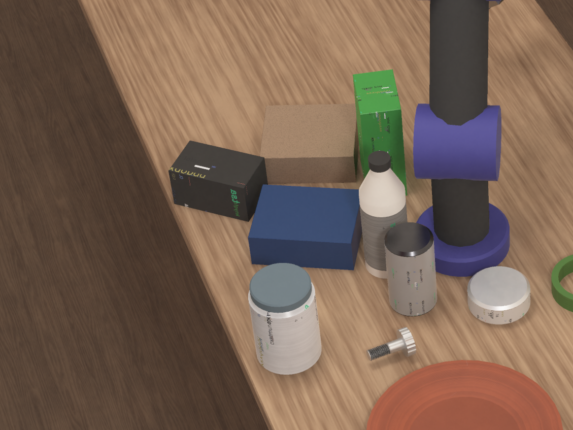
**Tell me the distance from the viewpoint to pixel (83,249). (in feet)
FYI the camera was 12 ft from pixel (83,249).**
12 ft

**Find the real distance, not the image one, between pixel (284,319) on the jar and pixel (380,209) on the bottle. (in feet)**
0.7 ft

